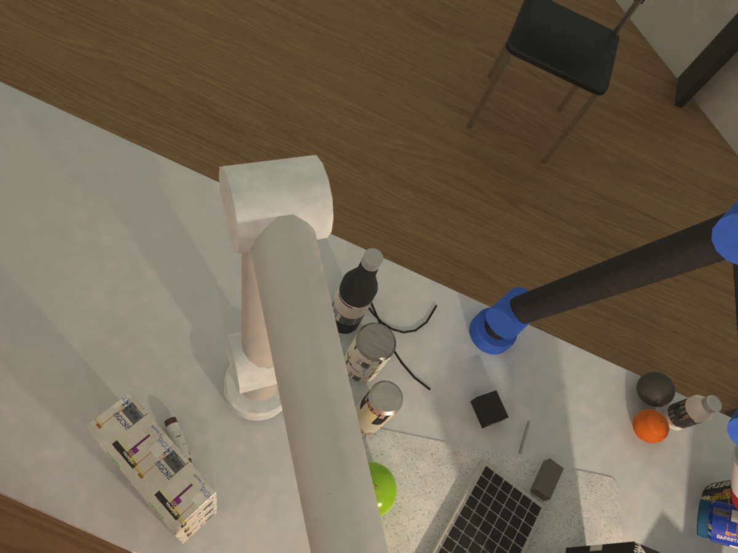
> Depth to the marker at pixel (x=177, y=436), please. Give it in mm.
866 millimeters
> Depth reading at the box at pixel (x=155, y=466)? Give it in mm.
650 millimeters
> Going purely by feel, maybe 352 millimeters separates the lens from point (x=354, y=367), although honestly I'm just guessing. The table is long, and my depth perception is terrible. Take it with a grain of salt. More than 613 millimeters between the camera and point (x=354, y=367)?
Yep
